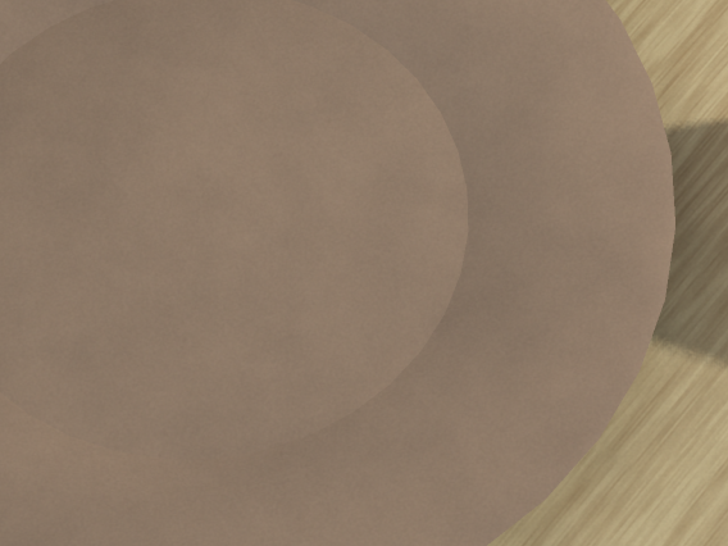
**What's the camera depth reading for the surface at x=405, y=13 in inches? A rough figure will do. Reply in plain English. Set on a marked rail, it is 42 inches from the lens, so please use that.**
The distance from the camera to the surface at x=405, y=13 is 42 inches.

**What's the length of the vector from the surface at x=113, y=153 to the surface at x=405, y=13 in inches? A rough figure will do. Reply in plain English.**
Going straight from the surface at x=113, y=153 to the surface at x=405, y=13 covers 4 inches.

